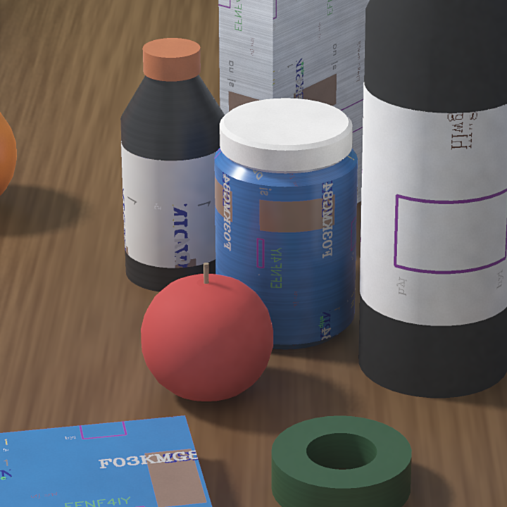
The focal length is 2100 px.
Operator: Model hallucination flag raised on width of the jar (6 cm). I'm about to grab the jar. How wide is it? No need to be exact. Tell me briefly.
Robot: Around 7 cm across.
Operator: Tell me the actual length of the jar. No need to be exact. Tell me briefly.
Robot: around 13 cm
